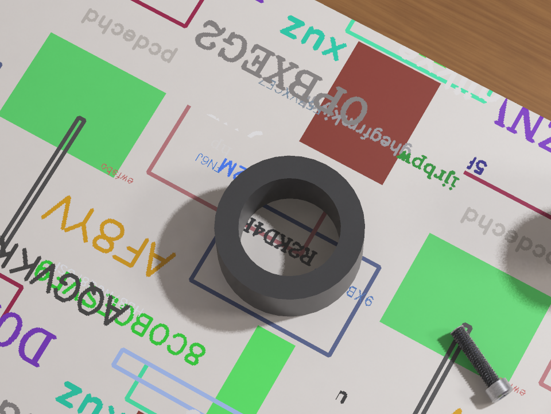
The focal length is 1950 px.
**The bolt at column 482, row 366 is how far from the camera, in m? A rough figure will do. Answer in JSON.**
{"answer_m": 1.4}

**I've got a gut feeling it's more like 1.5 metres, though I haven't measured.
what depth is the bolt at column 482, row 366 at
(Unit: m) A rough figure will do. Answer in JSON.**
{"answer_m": 1.4}

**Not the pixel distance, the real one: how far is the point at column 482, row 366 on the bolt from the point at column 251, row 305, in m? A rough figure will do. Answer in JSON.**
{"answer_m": 0.2}

